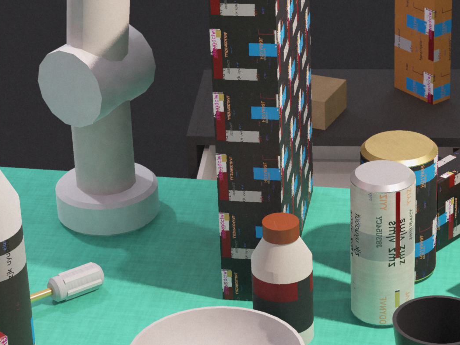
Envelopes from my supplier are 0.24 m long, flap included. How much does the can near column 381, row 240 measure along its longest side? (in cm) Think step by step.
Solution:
Depth ≈ 136.8 cm
Edge pixels: (382, 160), (382, 326)
Size in pixels = 326 - 160 = 166 px
Focal length ≈ 1650 px
Real size = depth × size in pixels / focal length = 136.8 × 166 / 1650 = 13.8 cm
